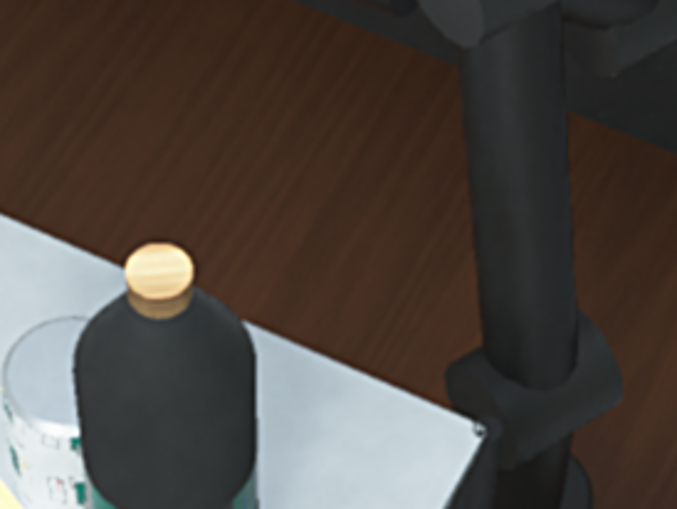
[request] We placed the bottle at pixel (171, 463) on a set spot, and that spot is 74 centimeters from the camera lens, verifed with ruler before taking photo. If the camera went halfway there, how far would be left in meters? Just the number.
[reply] 0.37
